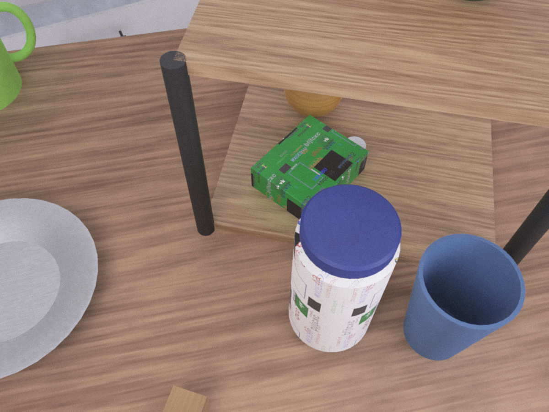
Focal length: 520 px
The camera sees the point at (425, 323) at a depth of 0.377 m.
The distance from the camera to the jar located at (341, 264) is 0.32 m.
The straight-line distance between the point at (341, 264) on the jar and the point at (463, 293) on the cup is 0.17 m.
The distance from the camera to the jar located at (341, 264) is 0.32 m.
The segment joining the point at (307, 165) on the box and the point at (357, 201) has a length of 0.165 m.
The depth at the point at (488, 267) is 0.401 m.
